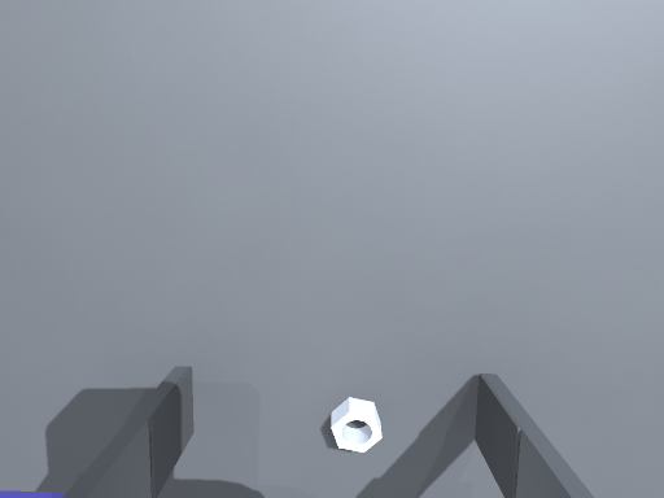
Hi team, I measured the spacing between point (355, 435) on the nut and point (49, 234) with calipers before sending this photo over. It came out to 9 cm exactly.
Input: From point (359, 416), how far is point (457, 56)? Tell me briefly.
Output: Straight line: 9 cm.
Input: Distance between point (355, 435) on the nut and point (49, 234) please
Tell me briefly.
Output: Straight line: 9 cm.
